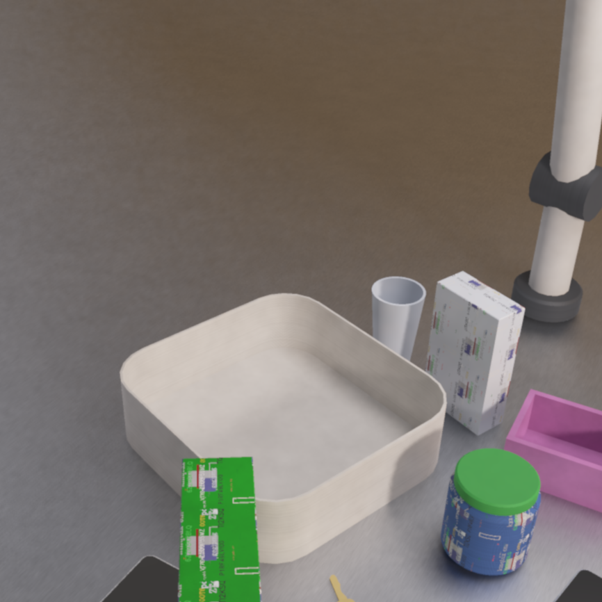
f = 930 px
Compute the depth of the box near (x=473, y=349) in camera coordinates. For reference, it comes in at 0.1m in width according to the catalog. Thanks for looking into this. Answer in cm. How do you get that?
Real span = 10.0 cm (as stated)
Edges: (429, 345), (514, 362)
Span in pixels = sqrt((514 - 429)^2 + (362 - 345)^2) = 87 px
Distance = focal length * real span / span in pixels = 930 * 10.0 / 87 = 106.9 cm
